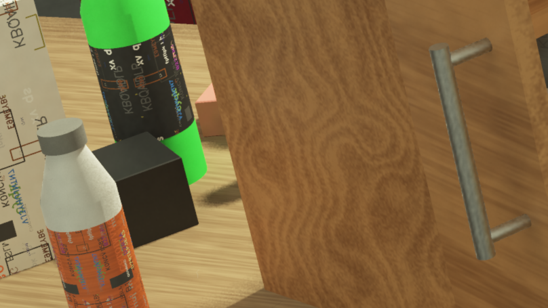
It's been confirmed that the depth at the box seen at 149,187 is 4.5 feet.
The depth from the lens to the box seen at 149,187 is 4.5 feet.
